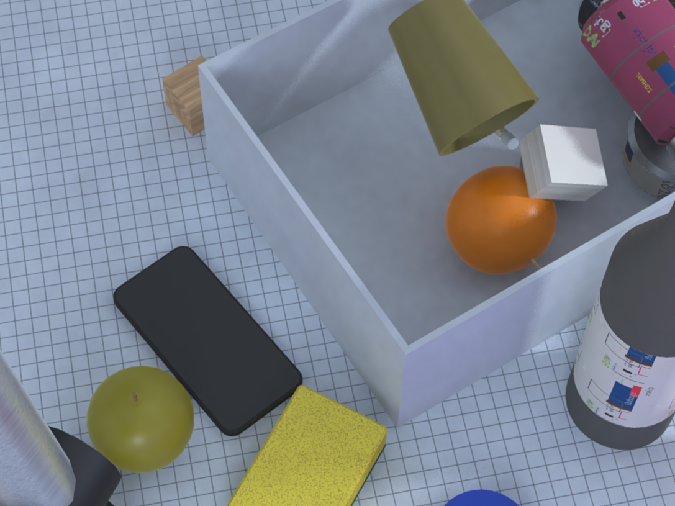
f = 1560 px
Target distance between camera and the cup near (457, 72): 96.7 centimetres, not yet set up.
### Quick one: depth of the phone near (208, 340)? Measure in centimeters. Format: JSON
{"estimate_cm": 110}

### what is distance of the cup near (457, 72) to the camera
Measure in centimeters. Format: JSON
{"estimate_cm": 103.5}

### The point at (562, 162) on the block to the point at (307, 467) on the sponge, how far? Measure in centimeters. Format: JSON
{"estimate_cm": 27}

